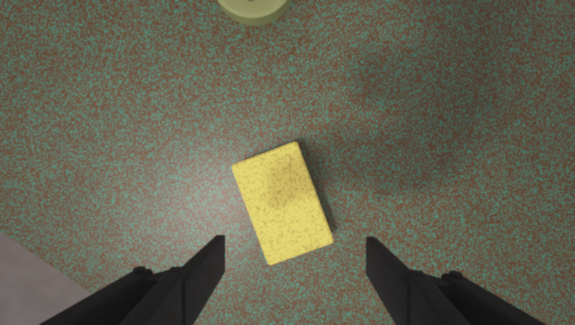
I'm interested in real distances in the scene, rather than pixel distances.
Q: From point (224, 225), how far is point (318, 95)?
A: 7 inches
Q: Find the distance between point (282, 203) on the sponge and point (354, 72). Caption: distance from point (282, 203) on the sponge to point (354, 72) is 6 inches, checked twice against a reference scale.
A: 6 inches
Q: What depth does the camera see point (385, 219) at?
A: 11 inches
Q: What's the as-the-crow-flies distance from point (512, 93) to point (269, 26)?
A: 10 inches
